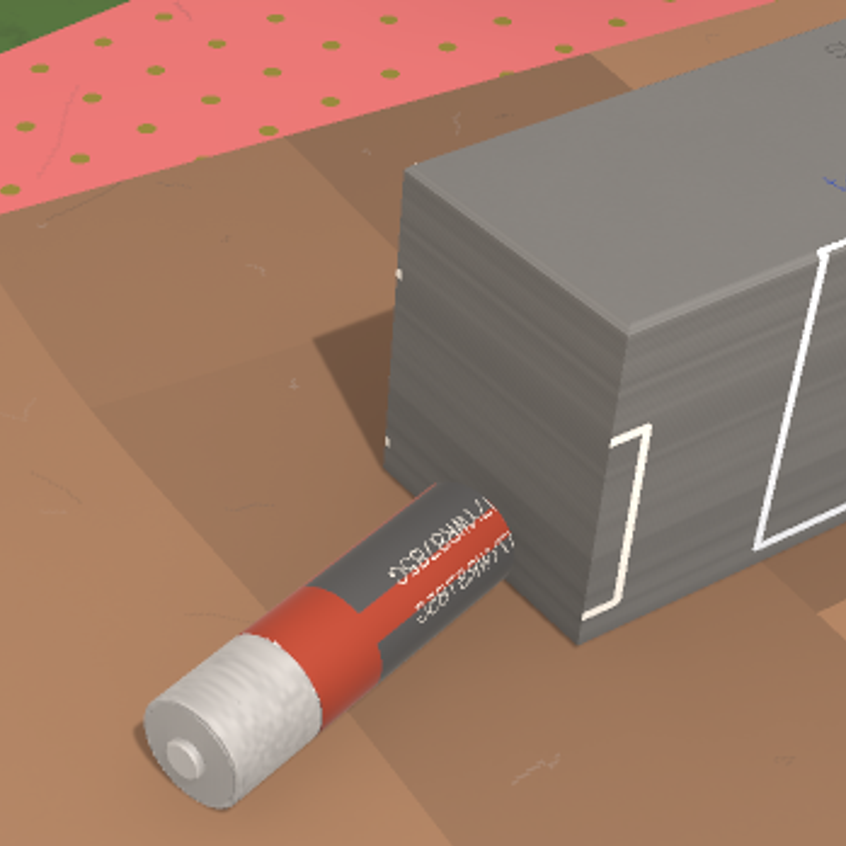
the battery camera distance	22.2 cm
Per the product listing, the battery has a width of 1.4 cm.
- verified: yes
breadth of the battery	1.4 cm
